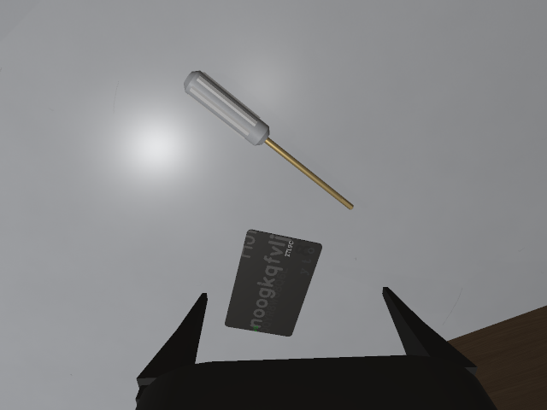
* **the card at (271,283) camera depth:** 0.235 meters
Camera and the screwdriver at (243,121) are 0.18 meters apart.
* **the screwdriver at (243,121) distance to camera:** 0.18 meters
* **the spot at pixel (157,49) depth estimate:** 0.178 meters
